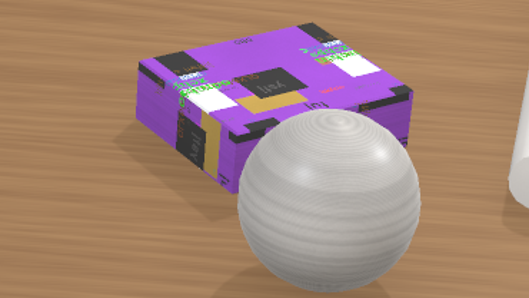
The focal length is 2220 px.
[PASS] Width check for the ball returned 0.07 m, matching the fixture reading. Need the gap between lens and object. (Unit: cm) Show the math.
Physical size ≈ 7.0 cm (as stated)
Endpoints: (238, 200), (419, 200)
Size in the image = 419 − 238 = 181 px
Distance = focal length × physical size ÷ size in the image = 2220 × 7.0 ÷ 181 = 85.9 cm
